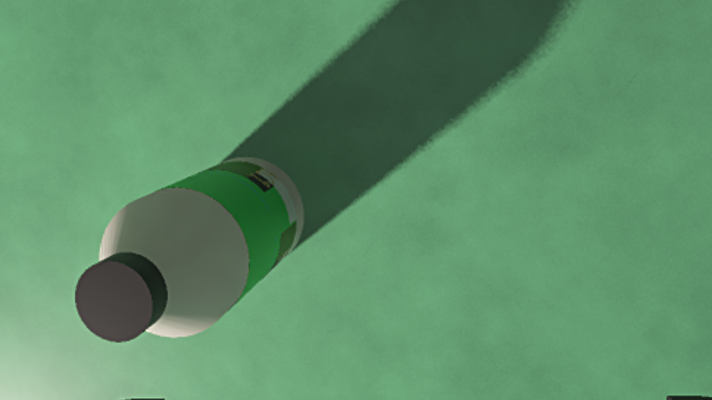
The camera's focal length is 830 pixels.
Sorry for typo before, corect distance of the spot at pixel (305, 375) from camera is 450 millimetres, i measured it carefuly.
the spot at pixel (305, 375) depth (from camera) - 450 millimetres
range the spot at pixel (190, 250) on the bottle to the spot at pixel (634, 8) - 229 millimetres
